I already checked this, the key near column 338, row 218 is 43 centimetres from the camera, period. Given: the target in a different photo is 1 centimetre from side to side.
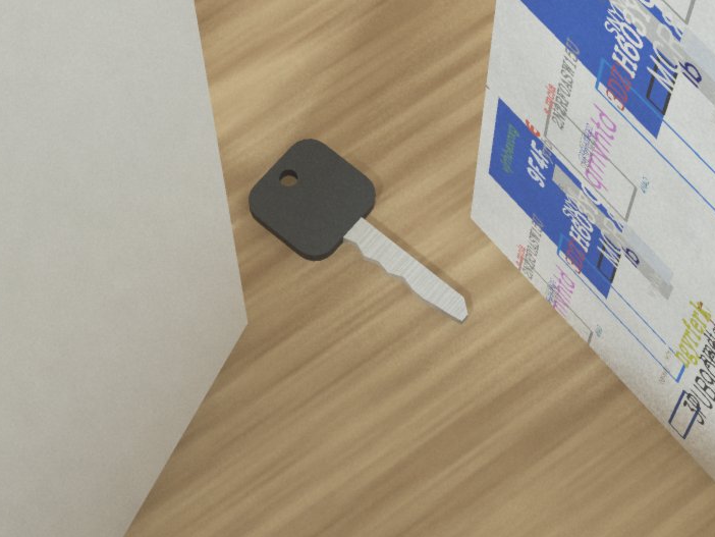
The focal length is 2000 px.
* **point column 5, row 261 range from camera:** 26.9 centimetres
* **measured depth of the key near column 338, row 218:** 43 centimetres
